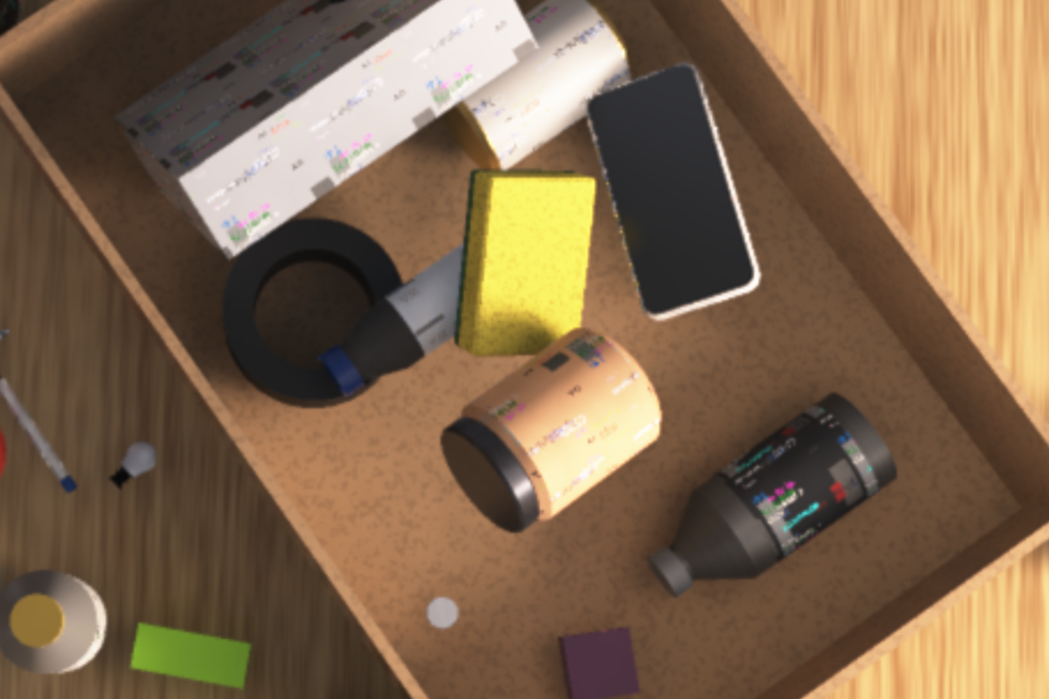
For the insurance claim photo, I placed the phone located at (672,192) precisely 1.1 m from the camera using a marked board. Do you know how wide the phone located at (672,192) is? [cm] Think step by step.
Distance from the camera ≈ 110.0 cm (your figure)
Endpoints: (613, 208), (728, 174)
Apparent span = √((728 − 613)² + (208 − 174)²) = 120 px
Focal length ≈ 2320 px
True span = distance from the camera × apparent span ÷ focal length = 110.0 × 120 ÷ 2320 = 5.7 cm
